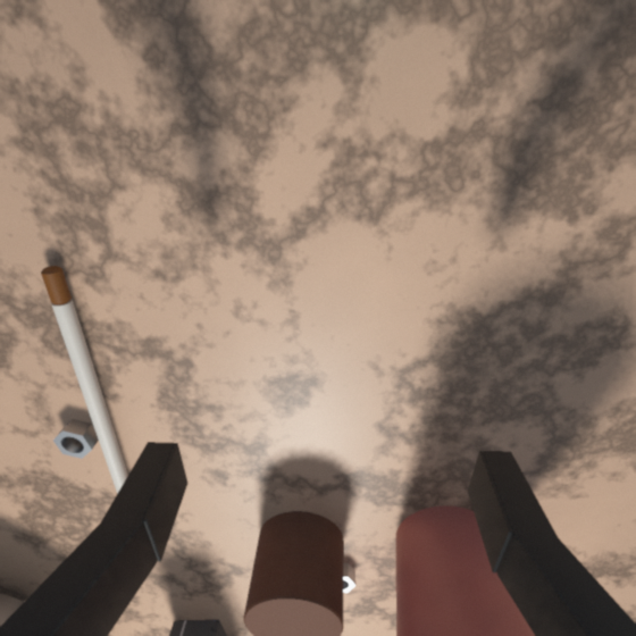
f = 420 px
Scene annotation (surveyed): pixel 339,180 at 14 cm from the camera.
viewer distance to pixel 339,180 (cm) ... 14
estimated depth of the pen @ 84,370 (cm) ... 18
